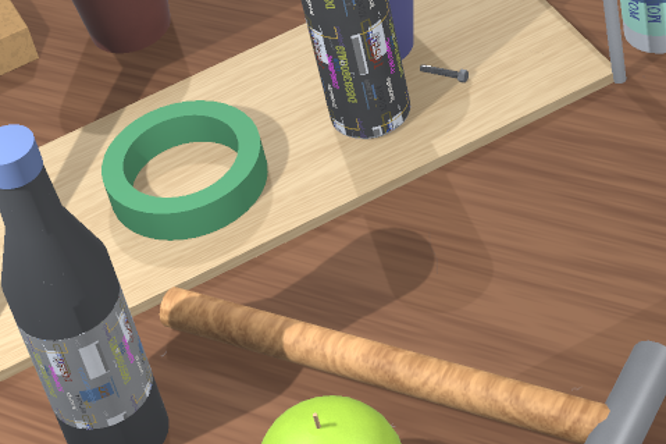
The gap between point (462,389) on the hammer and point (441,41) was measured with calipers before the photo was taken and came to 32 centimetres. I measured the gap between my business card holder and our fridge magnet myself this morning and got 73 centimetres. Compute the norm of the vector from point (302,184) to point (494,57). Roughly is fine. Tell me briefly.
16 centimetres
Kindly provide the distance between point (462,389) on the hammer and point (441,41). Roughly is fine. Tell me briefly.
Straight line: 32 centimetres.
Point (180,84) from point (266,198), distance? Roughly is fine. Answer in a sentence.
I get 14 centimetres.
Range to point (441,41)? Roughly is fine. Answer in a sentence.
The camera is 138 centimetres from point (441,41).
